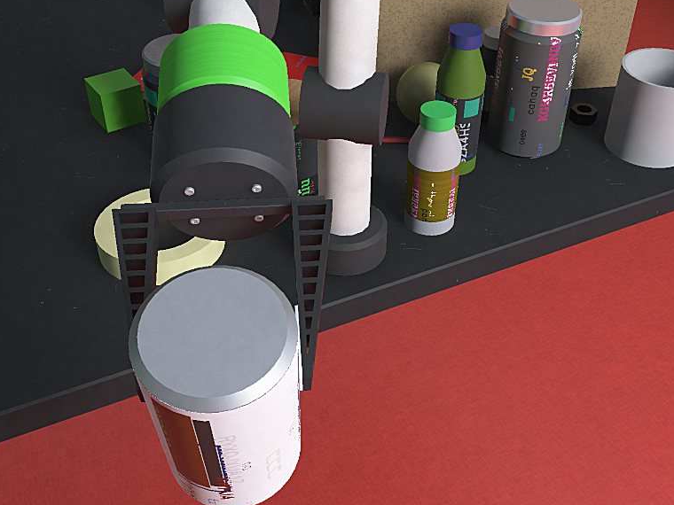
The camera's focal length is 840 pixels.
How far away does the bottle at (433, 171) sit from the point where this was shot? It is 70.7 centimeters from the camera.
It's 70.7 centimeters.
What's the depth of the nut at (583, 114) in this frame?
89.1 centimeters.
